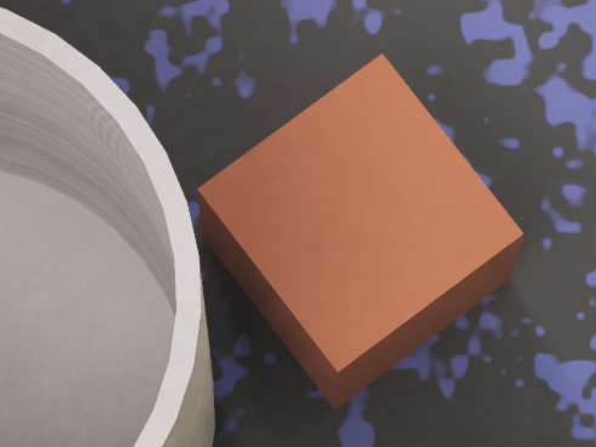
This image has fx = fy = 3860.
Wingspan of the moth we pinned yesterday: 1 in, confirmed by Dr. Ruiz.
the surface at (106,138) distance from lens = 19.6 in.
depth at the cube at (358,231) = 21.1 in.
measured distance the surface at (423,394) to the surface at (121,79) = 2.6 in.
